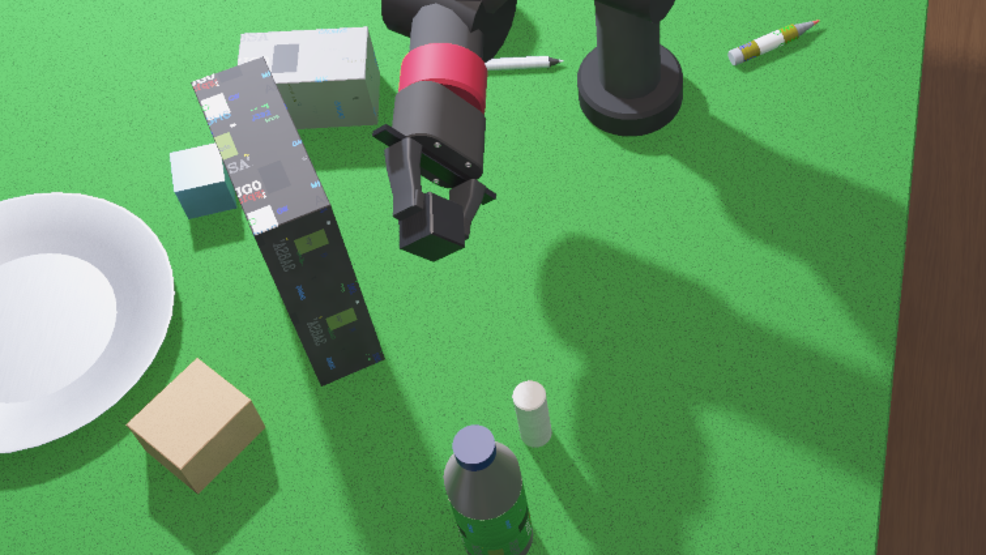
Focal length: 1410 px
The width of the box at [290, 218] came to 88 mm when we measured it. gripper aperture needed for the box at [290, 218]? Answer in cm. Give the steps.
Real size ≈ 8.8 cm (your figure)
So the width is 8.8 cm.
